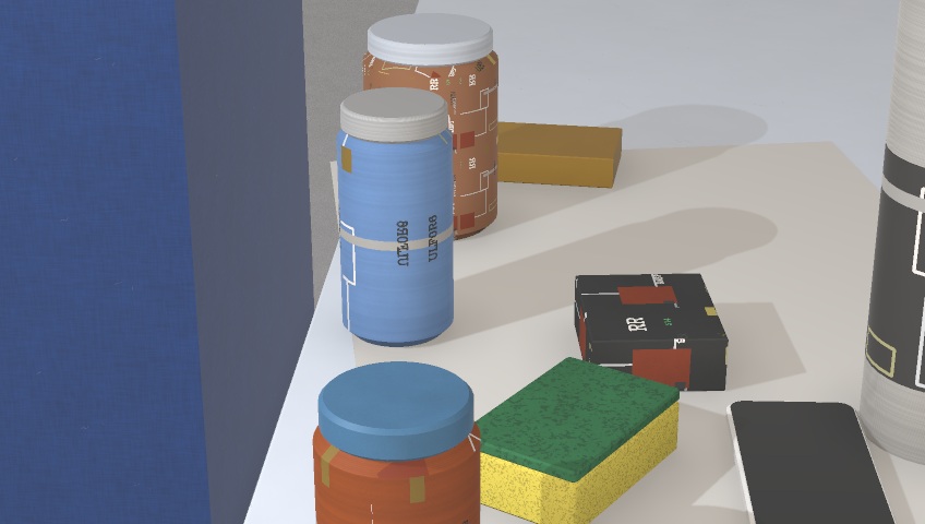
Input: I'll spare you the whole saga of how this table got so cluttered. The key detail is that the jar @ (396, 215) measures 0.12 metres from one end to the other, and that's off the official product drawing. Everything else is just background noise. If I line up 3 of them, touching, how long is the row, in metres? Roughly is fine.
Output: 0.36 metres
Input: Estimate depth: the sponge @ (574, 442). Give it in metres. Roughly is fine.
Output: 0.66 metres
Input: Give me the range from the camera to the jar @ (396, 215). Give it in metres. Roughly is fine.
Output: 0.77 metres
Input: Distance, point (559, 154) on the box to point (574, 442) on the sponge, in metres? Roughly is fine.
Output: 0.37 metres
